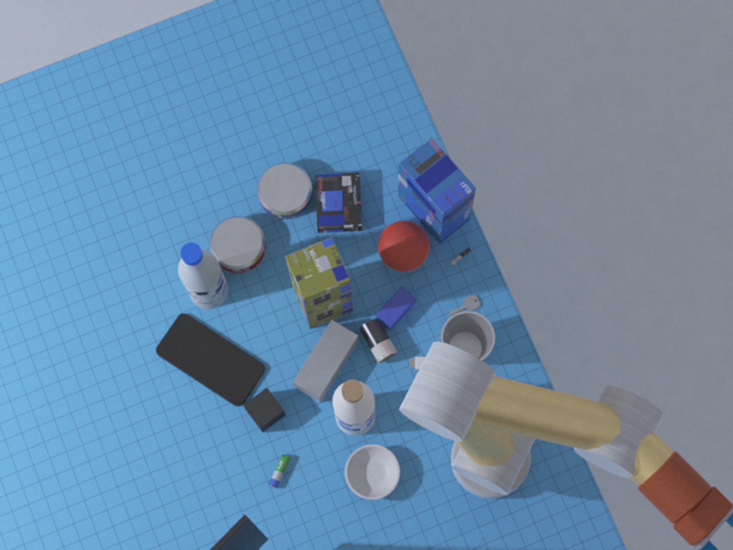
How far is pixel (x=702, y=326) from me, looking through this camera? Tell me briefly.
It's about 318 cm away.

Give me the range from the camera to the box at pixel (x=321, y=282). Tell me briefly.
About 223 cm from the camera.

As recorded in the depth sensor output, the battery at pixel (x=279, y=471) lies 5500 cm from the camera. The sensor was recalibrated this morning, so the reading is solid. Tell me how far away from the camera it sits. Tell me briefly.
About 236 cm, going by the photo. Is 5500 cm a typo?

